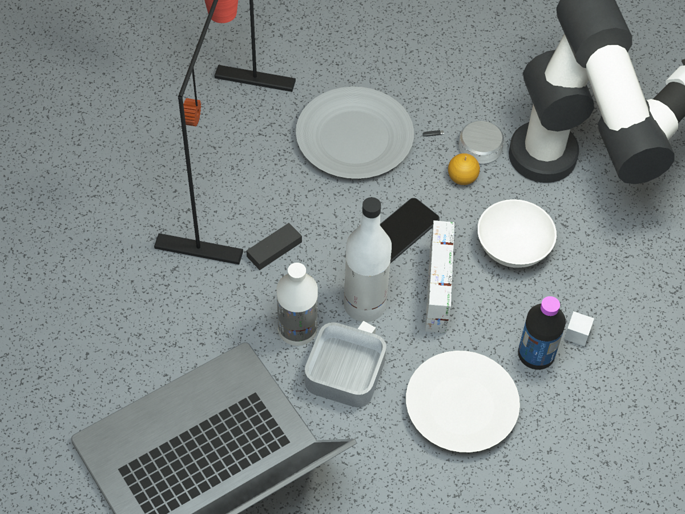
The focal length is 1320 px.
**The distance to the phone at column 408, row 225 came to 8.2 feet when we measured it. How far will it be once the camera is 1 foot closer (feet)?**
7.2 feet

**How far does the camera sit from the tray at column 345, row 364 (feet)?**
7.7 feet

